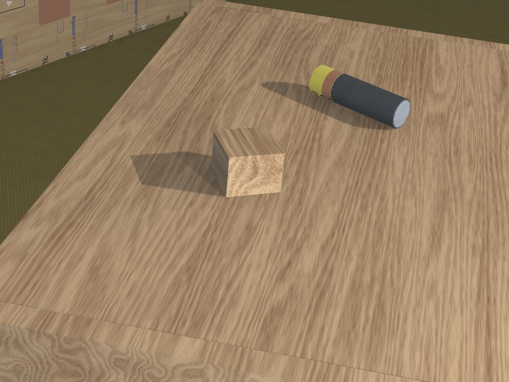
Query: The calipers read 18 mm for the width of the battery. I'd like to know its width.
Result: 18 mm
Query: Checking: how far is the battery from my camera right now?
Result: 551 mm
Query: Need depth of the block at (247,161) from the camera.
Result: 457 mm
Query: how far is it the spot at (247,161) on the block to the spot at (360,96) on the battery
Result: 119 mm
